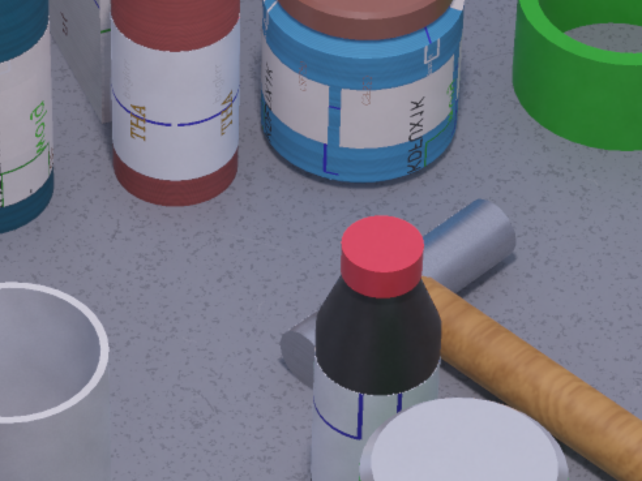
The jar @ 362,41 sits 1.64 m from the camera.
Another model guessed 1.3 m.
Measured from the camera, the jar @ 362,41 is 1.64 m away.
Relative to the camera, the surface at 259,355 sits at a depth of 1.62 m.
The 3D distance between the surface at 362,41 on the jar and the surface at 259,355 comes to 0.14 m.
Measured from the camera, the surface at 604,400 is 1.57 m away.
